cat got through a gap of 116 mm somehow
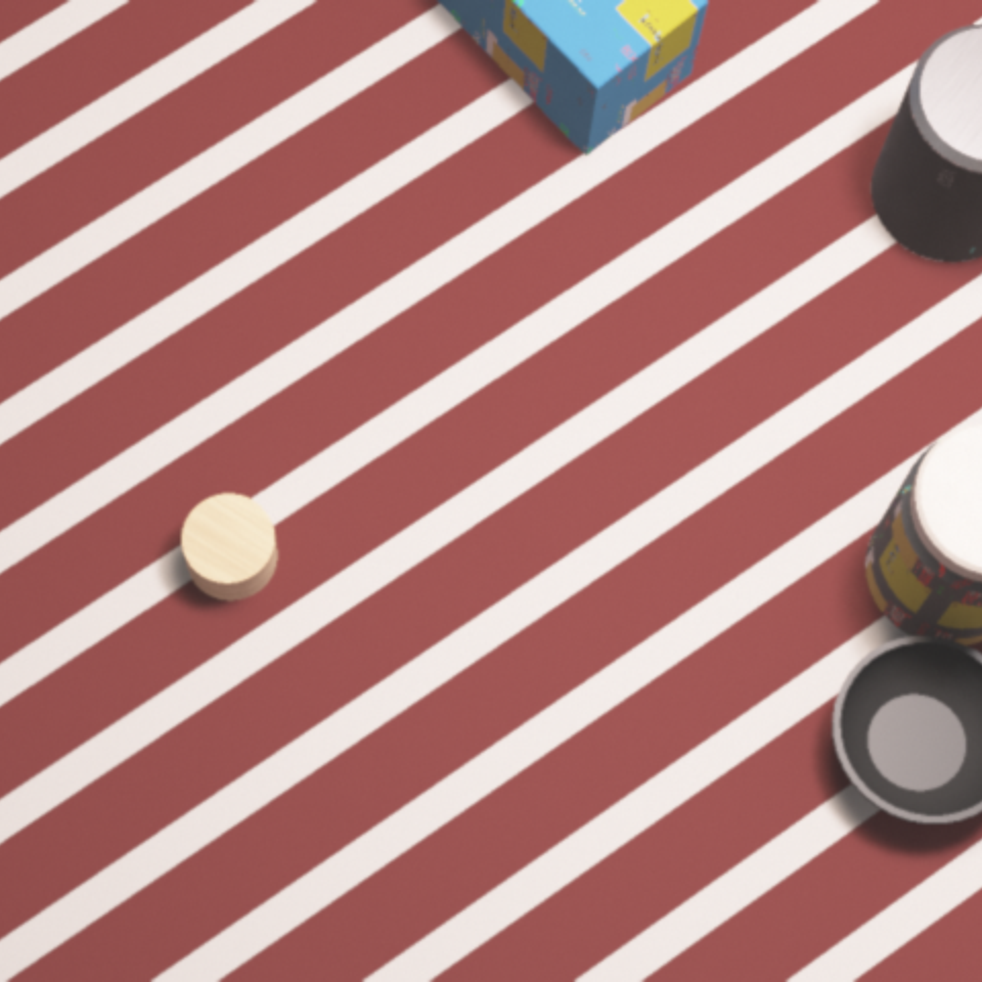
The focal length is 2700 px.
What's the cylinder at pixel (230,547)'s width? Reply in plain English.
42 mm
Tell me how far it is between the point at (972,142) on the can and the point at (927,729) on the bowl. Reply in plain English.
Close to 264 mm.
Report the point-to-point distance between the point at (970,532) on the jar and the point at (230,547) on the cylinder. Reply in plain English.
About 329 mm apart.
